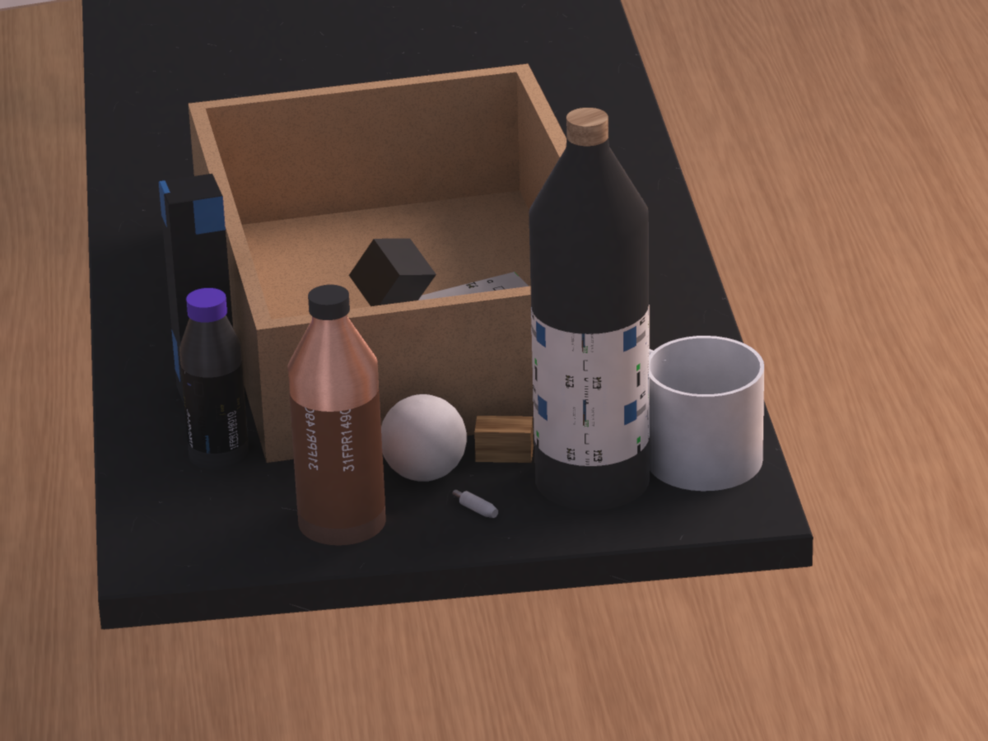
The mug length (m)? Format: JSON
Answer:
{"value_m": 0.12}
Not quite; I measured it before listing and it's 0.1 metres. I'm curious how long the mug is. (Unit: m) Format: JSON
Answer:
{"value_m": 0.1}
